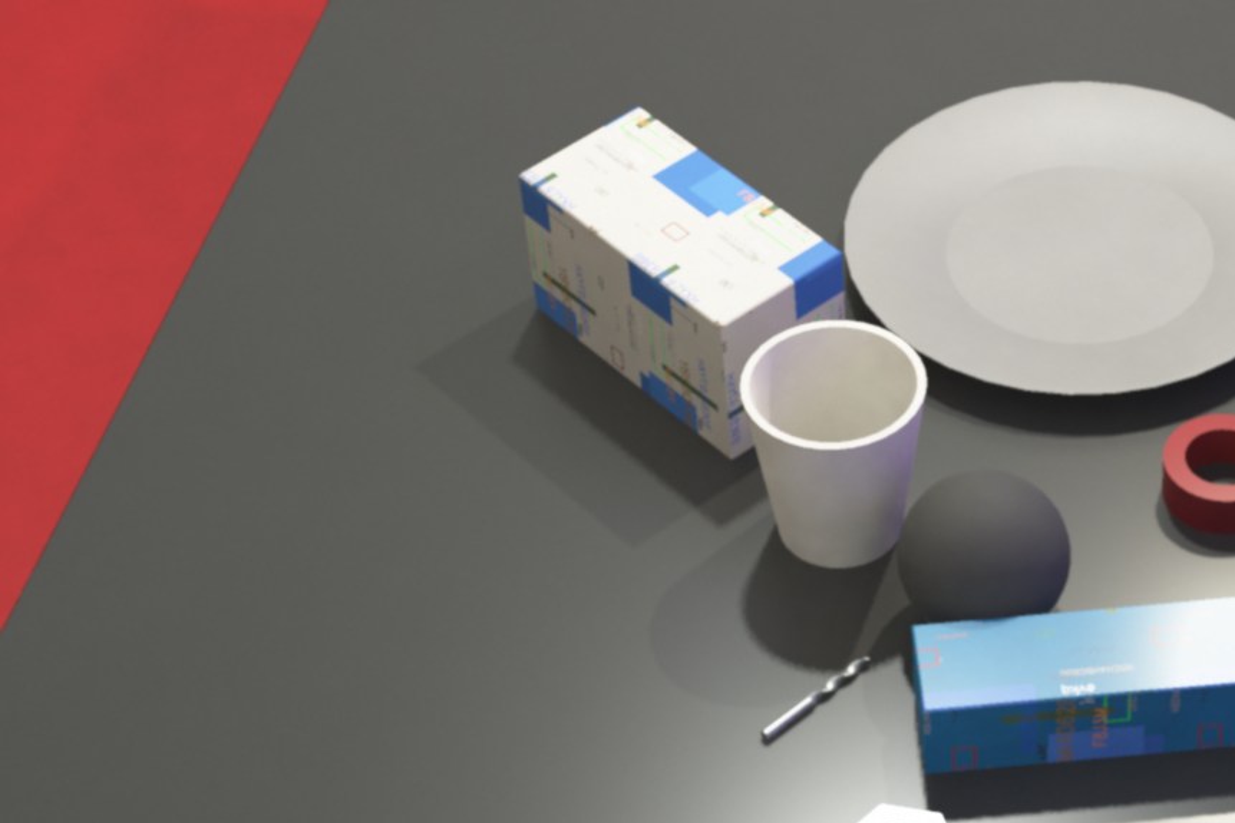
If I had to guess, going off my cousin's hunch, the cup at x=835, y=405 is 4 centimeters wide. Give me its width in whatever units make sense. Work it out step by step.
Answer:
Depth ~ 132.6 cm
Endpoints: (750, 429), (913, 456)
Apparent size = sqrt((913 - 750)**2 + (456 - 429)**2) = 165 px
Focal length ~ 3470 px
Actual size = depth * apparent size / focal length = 132.6 * 165 / 3470 = 6.3 cm
